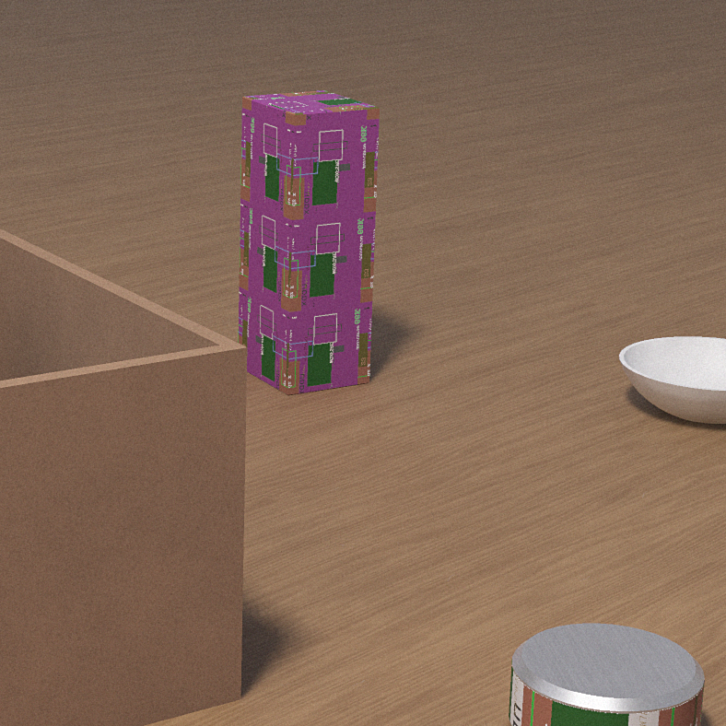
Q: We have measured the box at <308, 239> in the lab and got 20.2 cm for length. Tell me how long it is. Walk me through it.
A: Real size = 20.2 cm (from the question)
Answer: 20.2 cm
